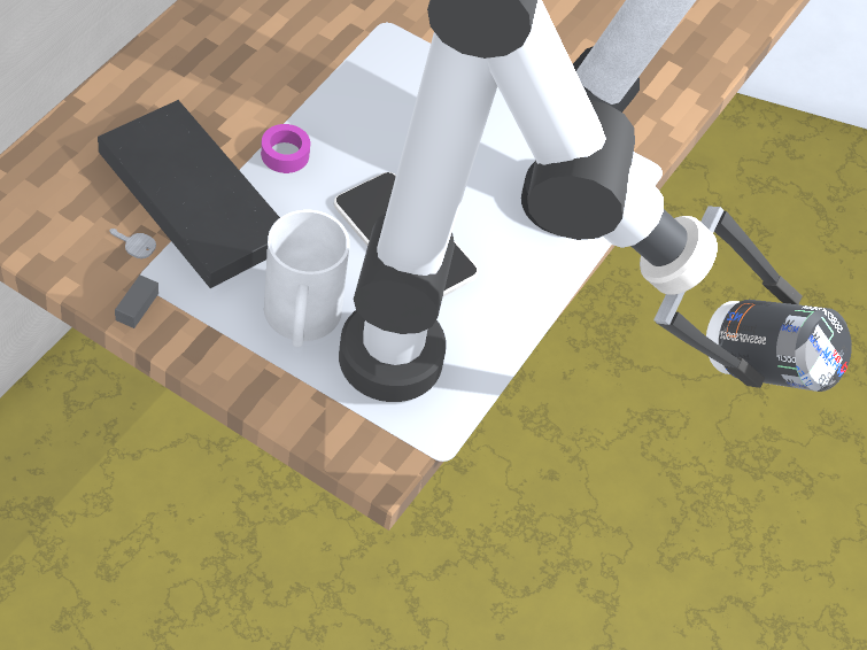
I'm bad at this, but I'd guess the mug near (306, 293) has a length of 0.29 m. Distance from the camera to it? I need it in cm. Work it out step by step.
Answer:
Real size ≈ 12.6 cm
Endpoints: (301, 345), (311, 210)
Apparent size = √((311 - 301)² + (345 - 210)²) = 135 px
Focal length ≈ 1830 px
Distance from the camera = focal length · real size / apparent size = 1830 · 12.6 / 135 = 170.8 cm
